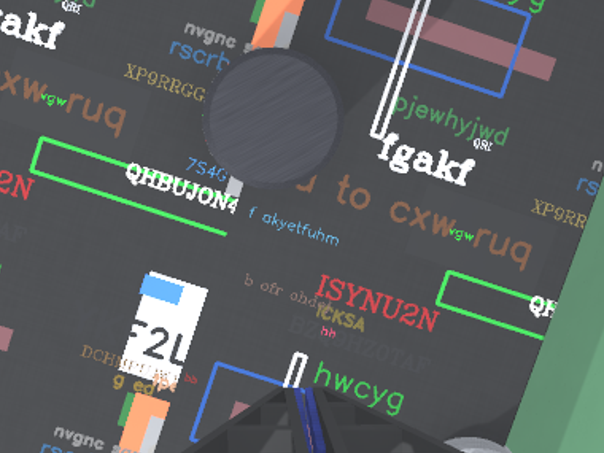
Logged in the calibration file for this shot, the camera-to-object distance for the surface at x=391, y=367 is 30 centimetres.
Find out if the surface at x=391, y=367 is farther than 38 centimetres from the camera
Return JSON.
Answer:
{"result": false}
